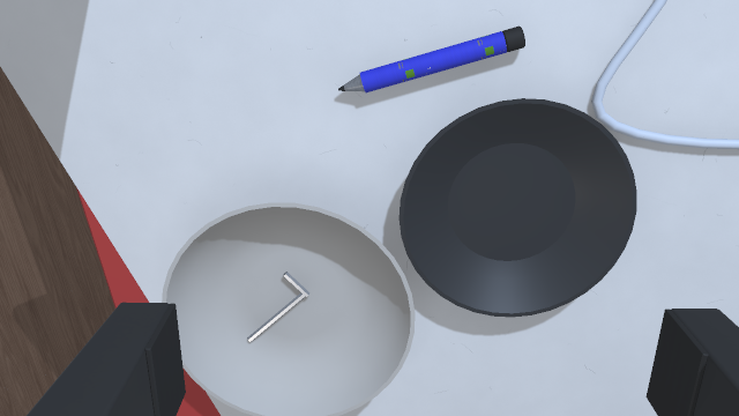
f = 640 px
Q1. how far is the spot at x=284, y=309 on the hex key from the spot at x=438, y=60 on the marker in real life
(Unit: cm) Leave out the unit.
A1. 20.8

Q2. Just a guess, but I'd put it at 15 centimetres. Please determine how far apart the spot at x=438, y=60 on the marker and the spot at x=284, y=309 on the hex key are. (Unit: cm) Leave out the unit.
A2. 20.8

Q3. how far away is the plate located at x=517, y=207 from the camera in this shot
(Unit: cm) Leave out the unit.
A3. 43.6

